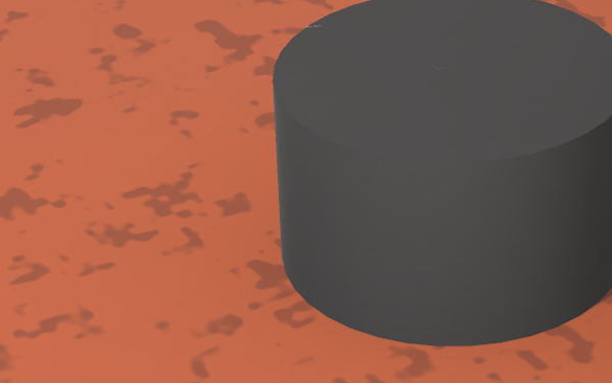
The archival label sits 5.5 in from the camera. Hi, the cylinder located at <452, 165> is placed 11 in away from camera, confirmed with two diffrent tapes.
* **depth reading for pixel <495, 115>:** 11 in.
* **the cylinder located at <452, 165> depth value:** 11 in.
